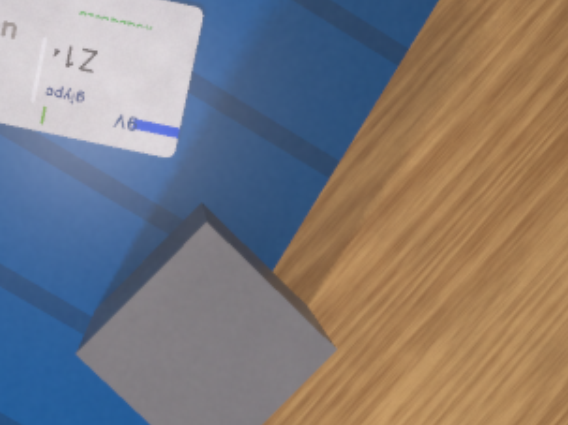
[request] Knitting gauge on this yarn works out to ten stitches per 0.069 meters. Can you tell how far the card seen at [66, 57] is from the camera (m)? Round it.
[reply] 0.27 meters.
